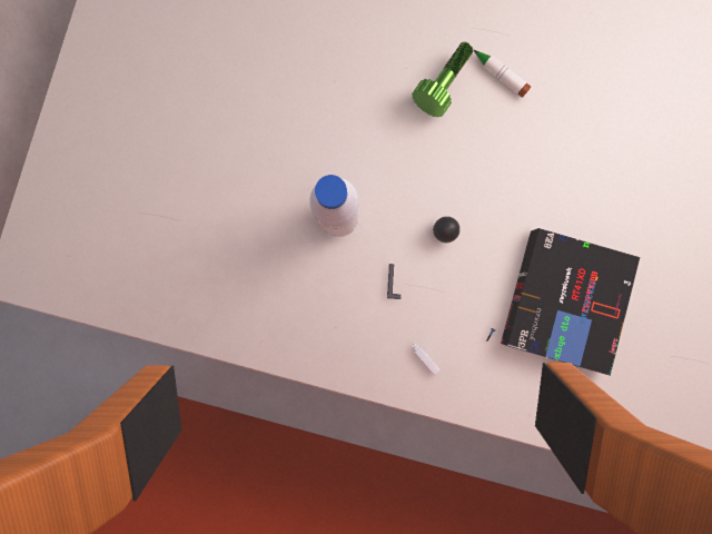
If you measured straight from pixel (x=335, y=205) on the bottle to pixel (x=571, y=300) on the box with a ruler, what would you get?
Approx. 31.8cm

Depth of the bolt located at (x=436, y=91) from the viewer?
Approx. 47.9cm

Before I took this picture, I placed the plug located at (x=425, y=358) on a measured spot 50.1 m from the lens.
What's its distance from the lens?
50.1 m can't be right. It looks like about 50.1cm.

